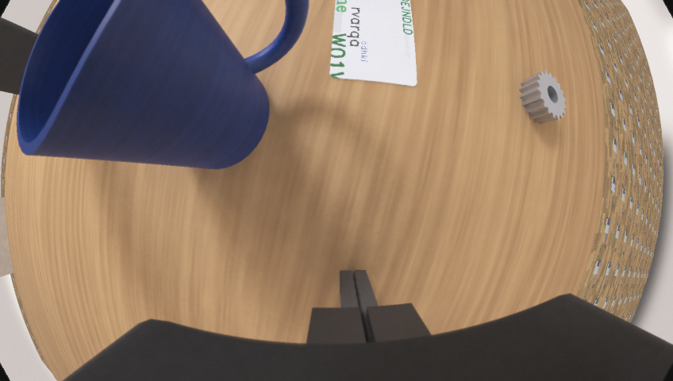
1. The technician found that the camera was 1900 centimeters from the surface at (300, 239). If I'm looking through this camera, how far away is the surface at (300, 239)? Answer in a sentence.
1900 centimeters can't be right. It looks like about 13.3 centimeters.
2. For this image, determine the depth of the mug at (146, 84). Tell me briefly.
About 3.7 centimeters from the camera.
